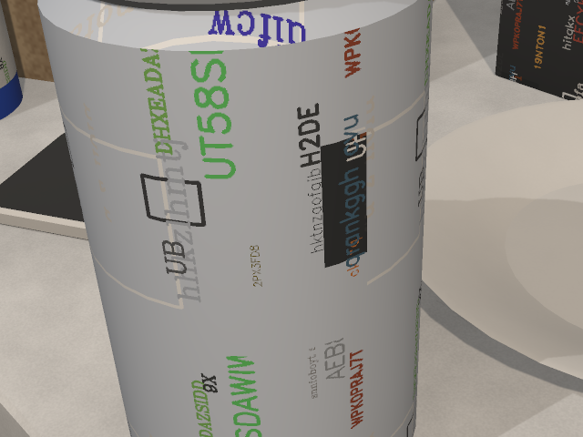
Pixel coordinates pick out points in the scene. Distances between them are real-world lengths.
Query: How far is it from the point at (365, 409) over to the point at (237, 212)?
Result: 2.6 inches.
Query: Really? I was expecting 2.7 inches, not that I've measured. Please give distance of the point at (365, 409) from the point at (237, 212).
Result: 2.6 inches.
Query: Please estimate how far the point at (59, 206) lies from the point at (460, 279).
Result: 6.3 inches.
